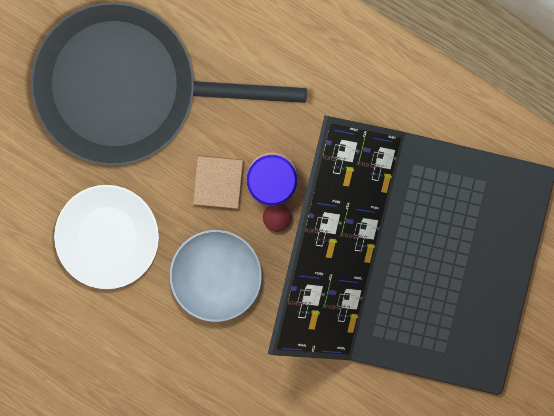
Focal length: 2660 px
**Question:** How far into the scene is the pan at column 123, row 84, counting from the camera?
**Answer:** About 13 feet

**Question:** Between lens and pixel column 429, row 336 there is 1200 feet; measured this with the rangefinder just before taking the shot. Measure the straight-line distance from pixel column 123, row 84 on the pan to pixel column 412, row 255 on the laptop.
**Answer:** About 1.6 feet

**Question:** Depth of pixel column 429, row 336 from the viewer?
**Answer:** About 13 feet, going by the photo. Is 1200 feet a typo?

